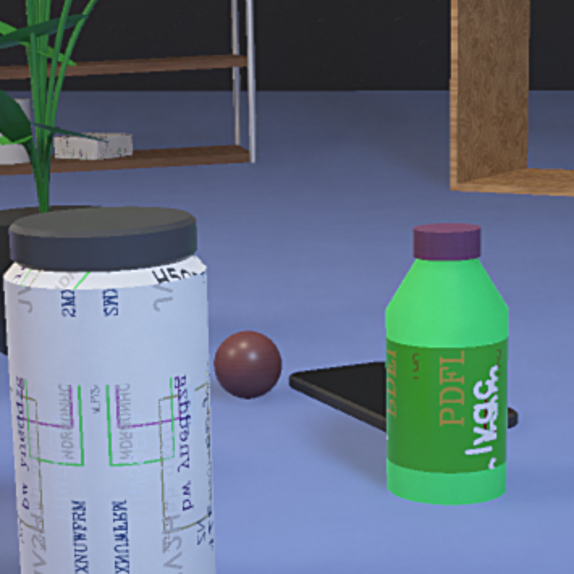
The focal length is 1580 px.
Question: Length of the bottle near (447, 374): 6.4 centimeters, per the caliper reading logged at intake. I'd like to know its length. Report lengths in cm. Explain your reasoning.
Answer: True size ≈ 6.4 cm, as given
There's nothing to calculate: the length is 6.4 cm.
